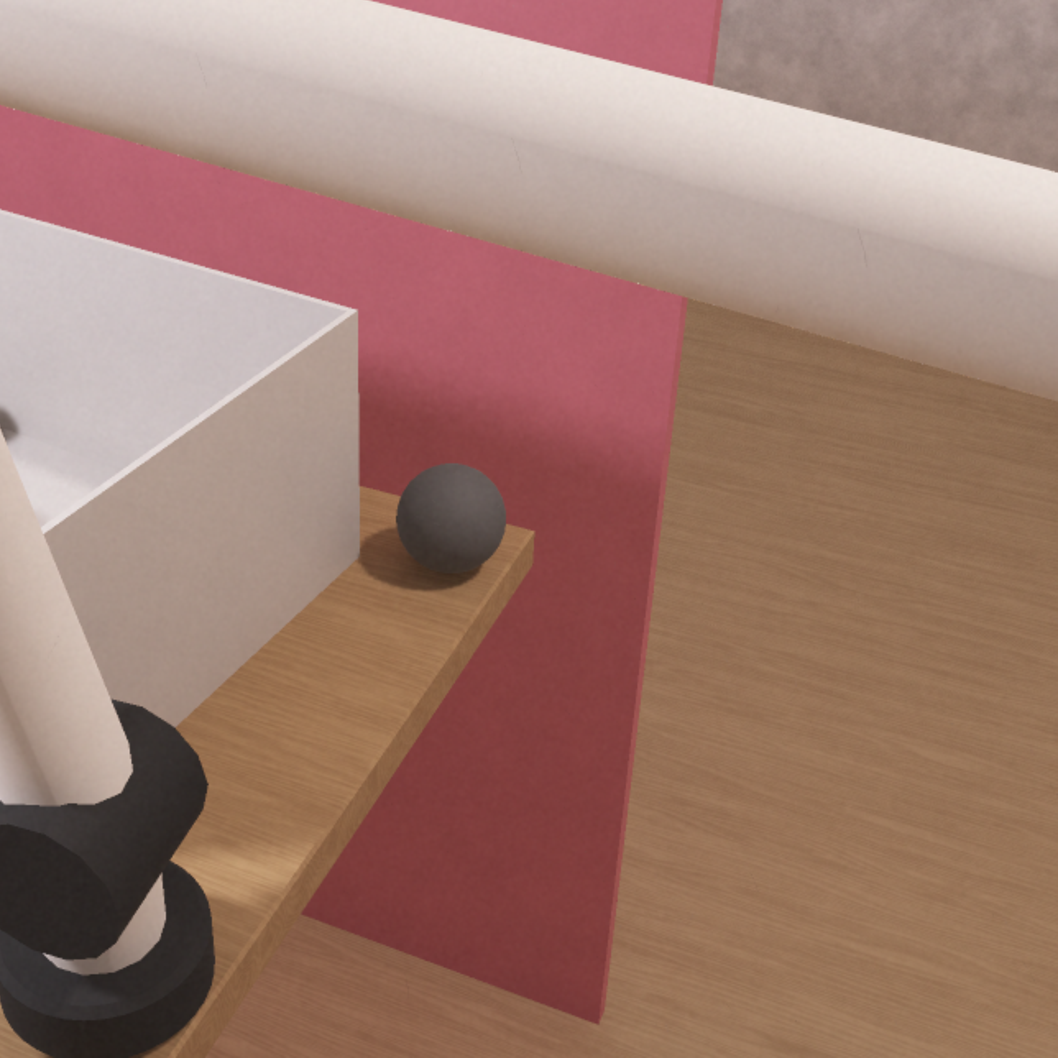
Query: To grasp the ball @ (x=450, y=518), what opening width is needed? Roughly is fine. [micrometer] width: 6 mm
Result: Roughly 6 cm. The 6 mm figure must have the wrong number or unit.
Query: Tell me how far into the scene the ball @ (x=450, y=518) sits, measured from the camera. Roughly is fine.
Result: It's roughly 91 cm from the lens.
